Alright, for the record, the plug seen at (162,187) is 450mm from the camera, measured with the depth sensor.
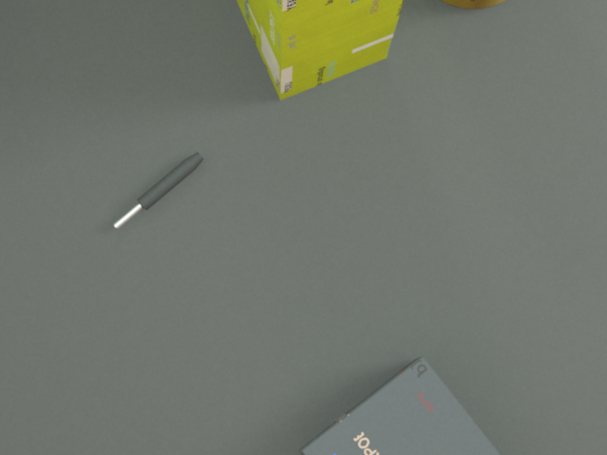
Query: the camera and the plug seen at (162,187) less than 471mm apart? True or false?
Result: true
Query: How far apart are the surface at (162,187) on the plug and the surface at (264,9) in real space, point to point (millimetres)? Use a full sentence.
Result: A straight line from the surface at (162,187) on the plug to the surface at (264,9) would be 98mm long.
